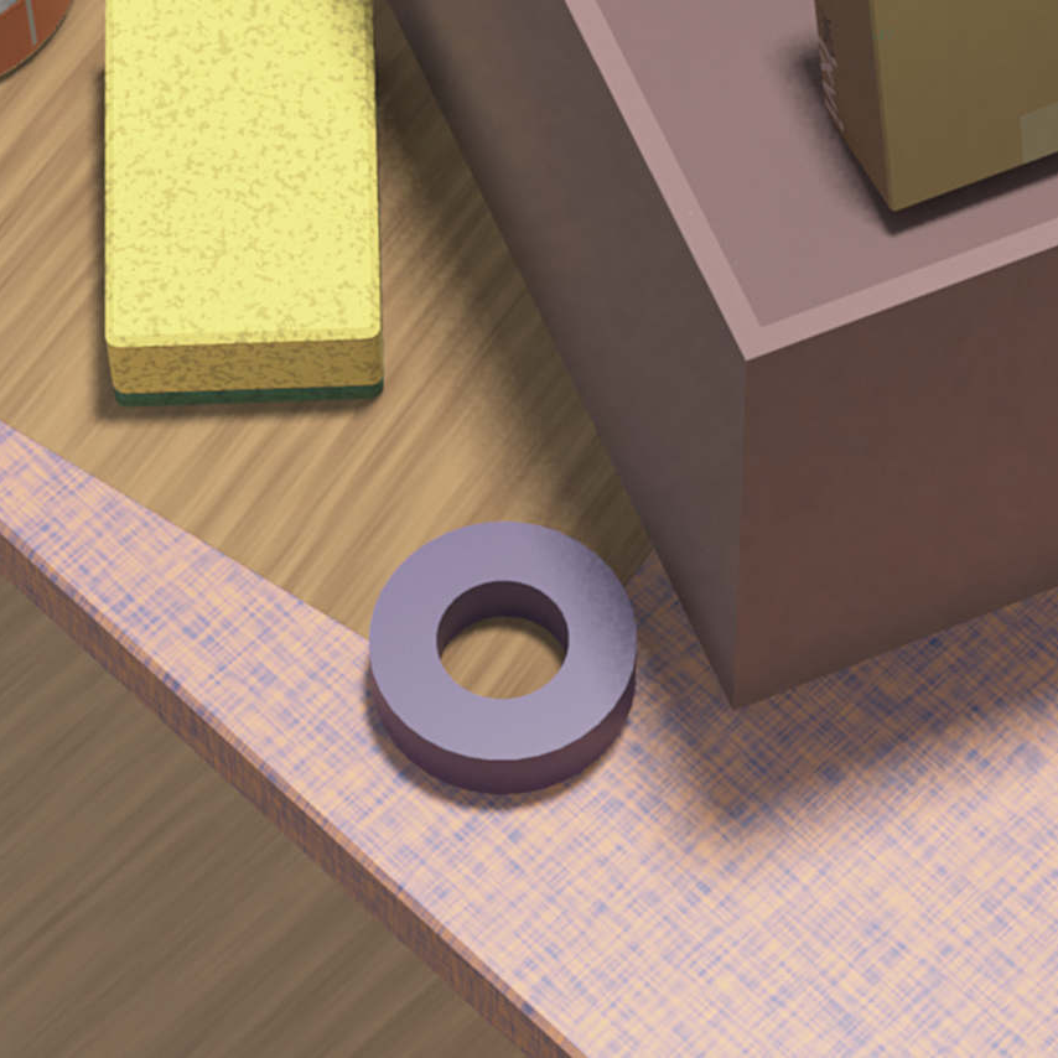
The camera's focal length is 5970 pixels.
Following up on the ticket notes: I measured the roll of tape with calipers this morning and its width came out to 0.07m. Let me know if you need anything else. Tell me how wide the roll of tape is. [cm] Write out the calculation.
True span ≈ 7.0 cm (given)
There's nothing to calculate: the width is 7.0 cm.
